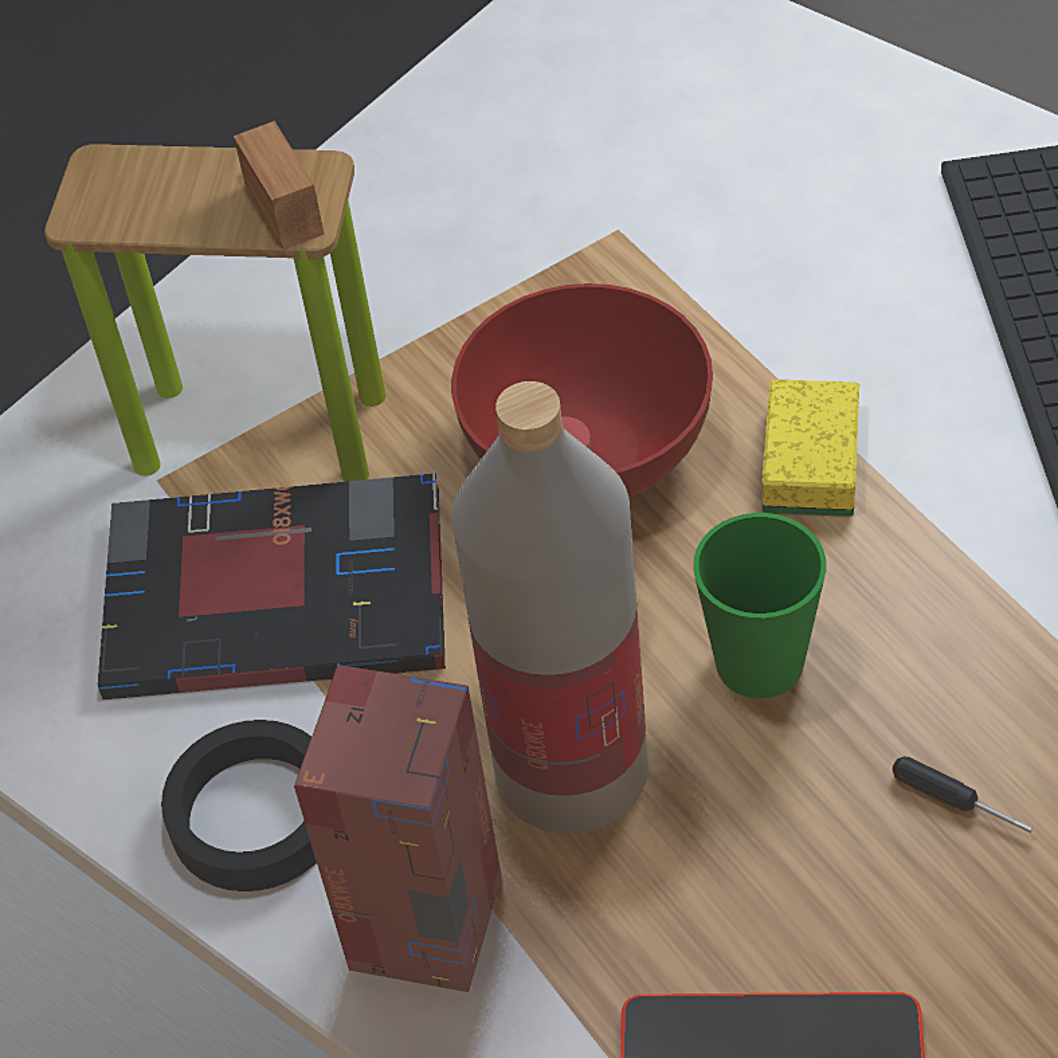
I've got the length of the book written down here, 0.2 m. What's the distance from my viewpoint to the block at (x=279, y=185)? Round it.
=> 1.2 m
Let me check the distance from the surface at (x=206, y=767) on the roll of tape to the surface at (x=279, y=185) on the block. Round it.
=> 0.3 m
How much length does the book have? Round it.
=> 0.2 m
